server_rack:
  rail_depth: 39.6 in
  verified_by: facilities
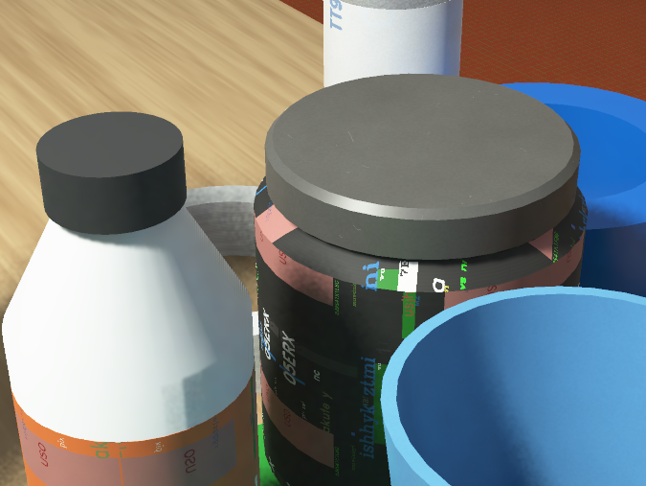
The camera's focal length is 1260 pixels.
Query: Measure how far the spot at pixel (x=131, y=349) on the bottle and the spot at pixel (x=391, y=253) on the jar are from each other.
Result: roughly 2.9 in
